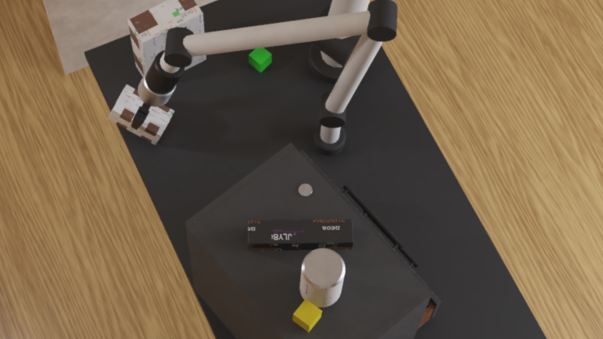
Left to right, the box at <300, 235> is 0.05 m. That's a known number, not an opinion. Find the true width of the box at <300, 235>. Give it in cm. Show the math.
Actual size: about 5.0 cm, as given
So the width is 5.0 cm.
